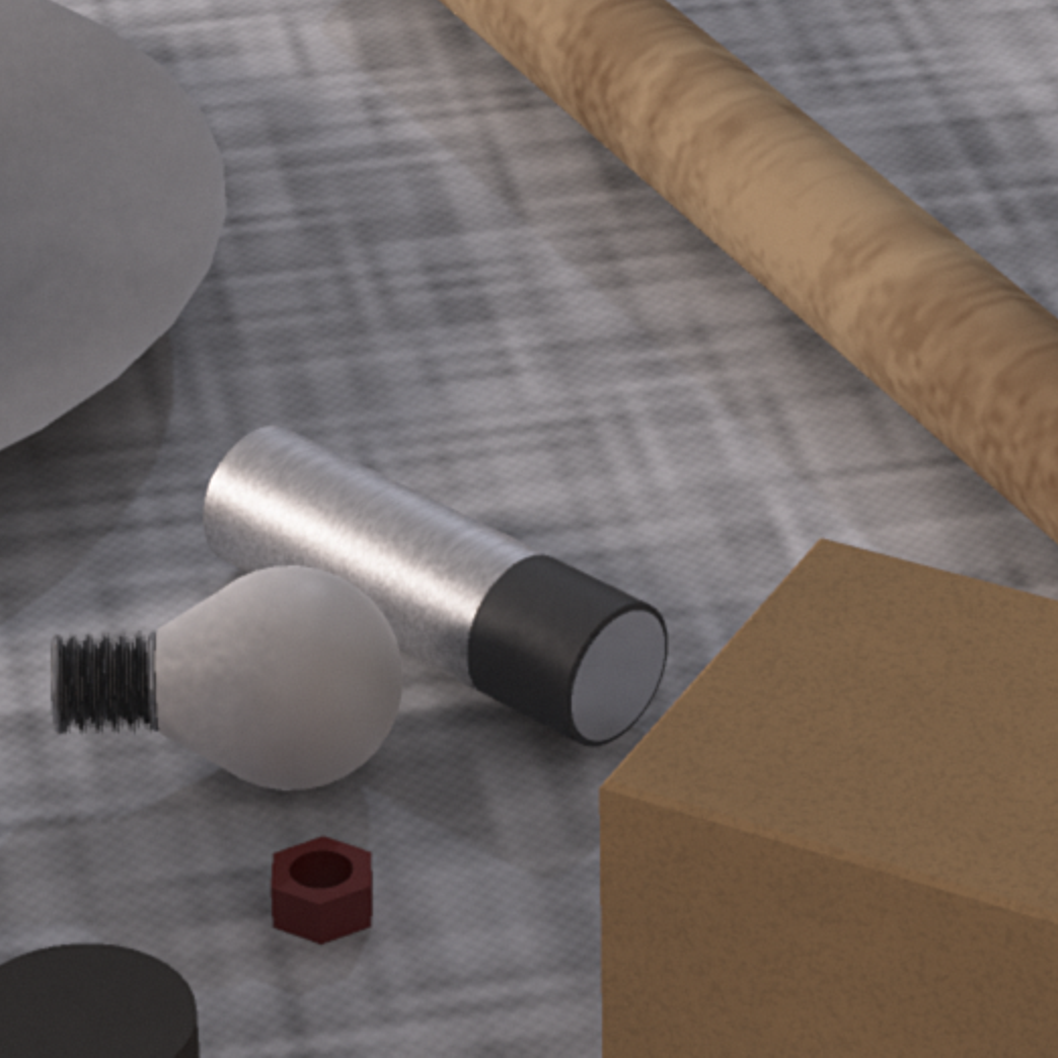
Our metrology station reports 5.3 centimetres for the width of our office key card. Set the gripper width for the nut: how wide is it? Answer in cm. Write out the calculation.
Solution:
Depth ≈ 63.3 cm
Opposite edges: (270, 889), (371, 889)
Apparent span = 371 - 270 = 101 px
Focal length ≈ 4940 px
Physical span = depth * apparent span / focal length = 63.3 * 101 / 4940 = 1.3 cm
